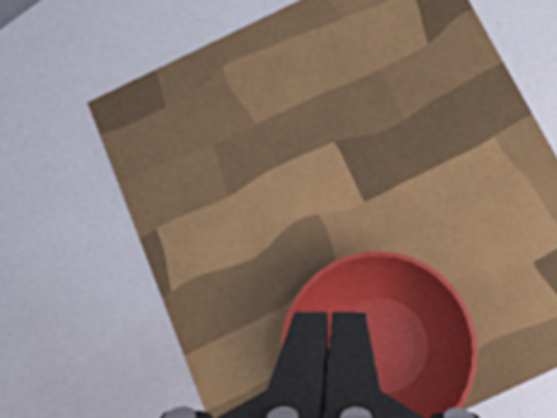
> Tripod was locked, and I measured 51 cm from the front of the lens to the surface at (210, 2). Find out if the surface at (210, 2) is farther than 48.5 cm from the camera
Yes.
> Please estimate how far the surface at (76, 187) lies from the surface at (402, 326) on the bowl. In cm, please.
30.7 cm.
